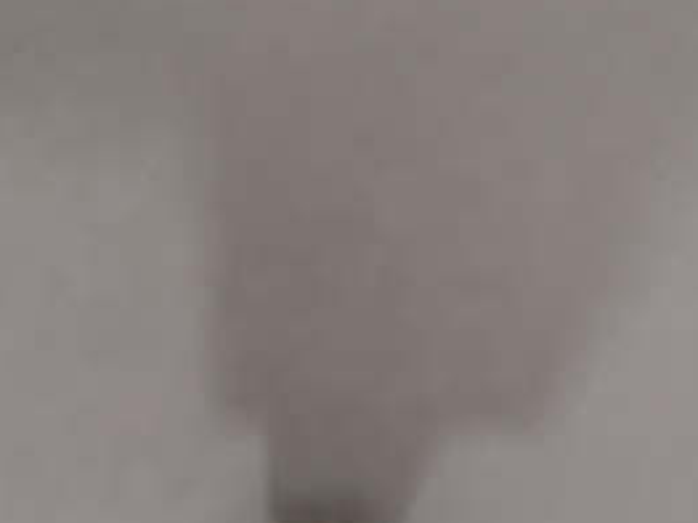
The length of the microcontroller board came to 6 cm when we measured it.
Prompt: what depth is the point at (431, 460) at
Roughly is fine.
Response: 13 cm

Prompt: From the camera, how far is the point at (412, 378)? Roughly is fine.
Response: 12 cm

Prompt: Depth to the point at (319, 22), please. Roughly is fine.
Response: 10 cm

